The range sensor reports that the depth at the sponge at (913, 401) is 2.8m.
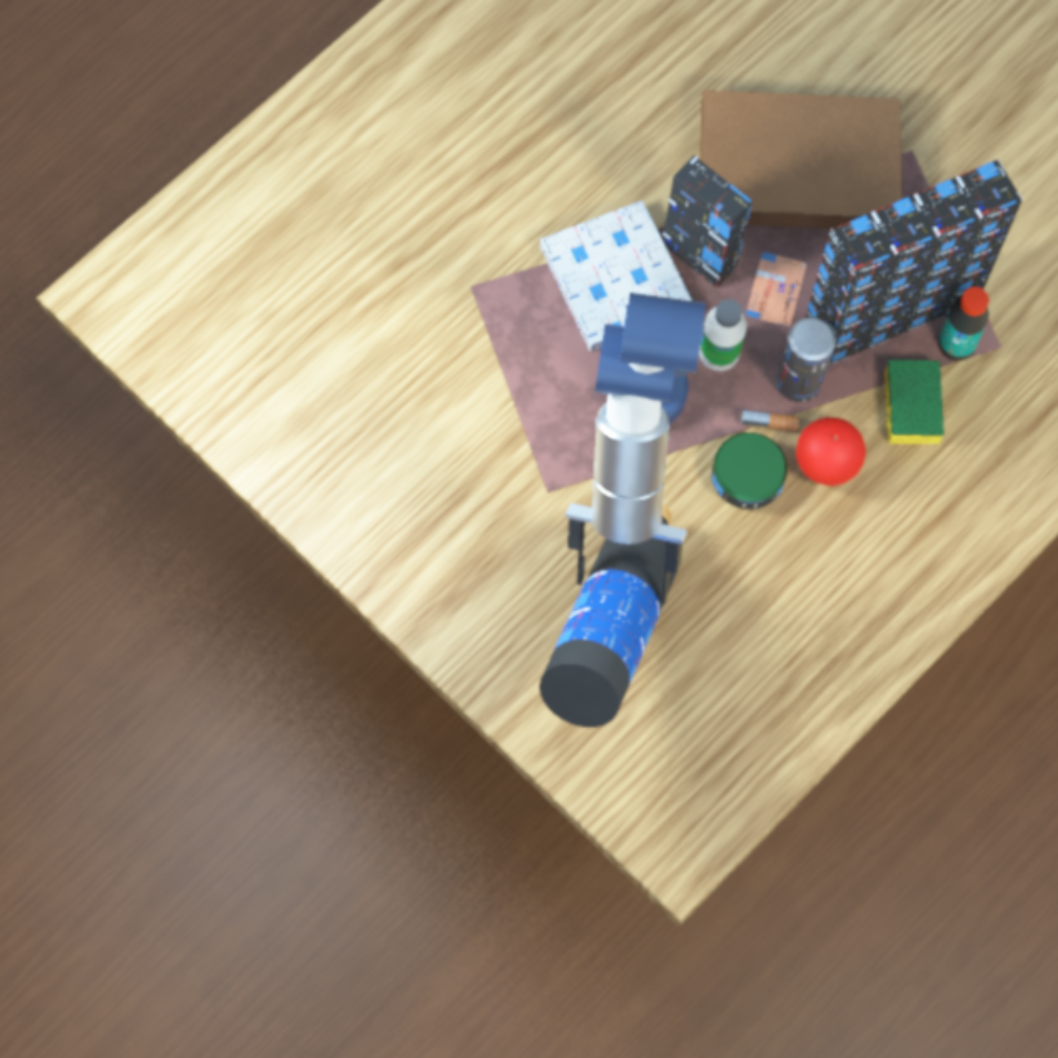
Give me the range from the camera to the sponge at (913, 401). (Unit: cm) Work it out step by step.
Distance from the camera ≈ 280.0 cm, as given
There's nothing to calculate: the depth is 280.0 cm.
